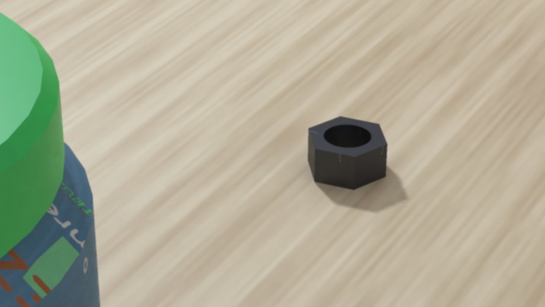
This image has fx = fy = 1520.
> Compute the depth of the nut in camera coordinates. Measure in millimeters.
It's 393 millimeters away.
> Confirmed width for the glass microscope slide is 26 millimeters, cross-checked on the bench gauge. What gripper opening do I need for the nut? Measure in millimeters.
Somewhere near 21 millimeters.
